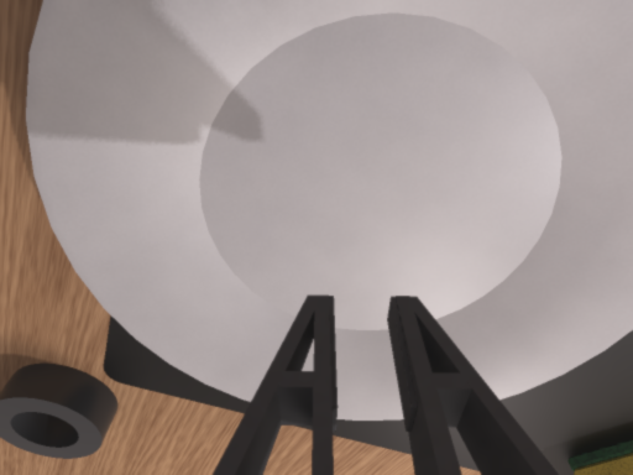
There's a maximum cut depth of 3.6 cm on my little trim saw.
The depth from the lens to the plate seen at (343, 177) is 13.5 cm.
